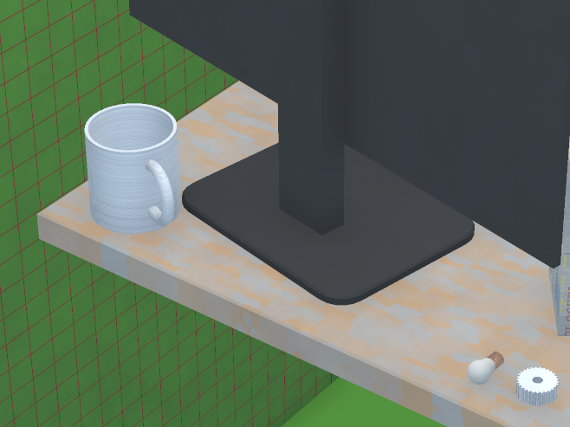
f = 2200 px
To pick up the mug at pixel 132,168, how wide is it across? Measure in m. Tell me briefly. It's about 0.08 meters across.
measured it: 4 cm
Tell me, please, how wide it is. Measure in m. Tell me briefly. 0.04 meters wide.
